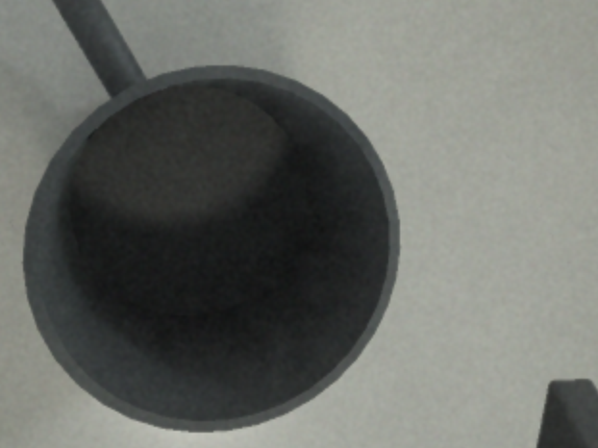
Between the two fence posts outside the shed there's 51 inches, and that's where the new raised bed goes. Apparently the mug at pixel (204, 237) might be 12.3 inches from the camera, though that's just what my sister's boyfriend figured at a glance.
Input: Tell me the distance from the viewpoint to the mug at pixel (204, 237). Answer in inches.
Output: about 9.2 inches
